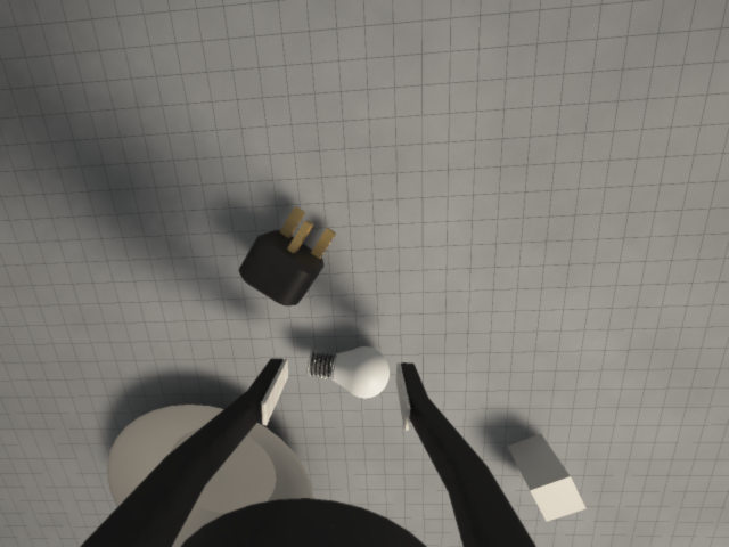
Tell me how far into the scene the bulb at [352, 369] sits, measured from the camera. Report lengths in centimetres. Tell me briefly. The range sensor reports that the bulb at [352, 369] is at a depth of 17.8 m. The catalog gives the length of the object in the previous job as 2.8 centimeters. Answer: 17.8 m can't be right. It looks like about 17.8 centimeters.
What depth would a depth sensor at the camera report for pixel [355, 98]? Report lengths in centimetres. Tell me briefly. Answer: The depth is 16.5 centimeters.
